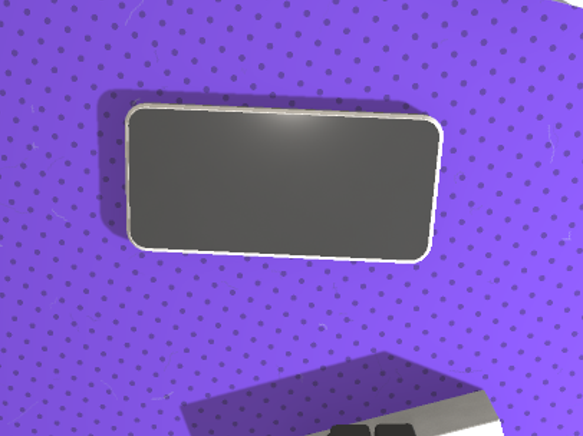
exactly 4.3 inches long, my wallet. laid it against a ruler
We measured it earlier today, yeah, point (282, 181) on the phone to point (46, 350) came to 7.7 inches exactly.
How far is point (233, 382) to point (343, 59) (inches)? approx. 8.6 inches
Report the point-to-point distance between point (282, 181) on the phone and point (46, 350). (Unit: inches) 7.7 inches
